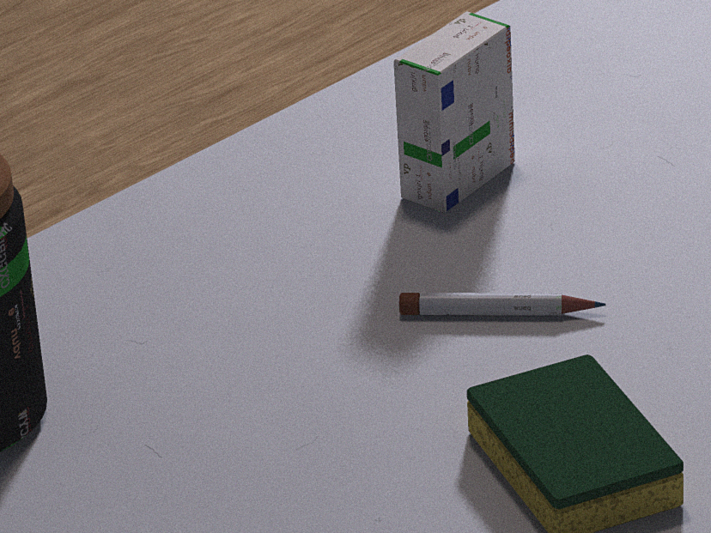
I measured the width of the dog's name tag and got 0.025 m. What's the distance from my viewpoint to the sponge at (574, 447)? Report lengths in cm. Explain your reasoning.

True span ≈ 7.5 cm
Edge pixels: (516, 492), (631, 402)
Span in the image = √((631 − 516)² + (492 − 402)²) = 146 px
Focal length ≈ 3510 px
Depth = focal length × true span / span in the image = 3510 × 7.5 / 146 = 180.3 cm
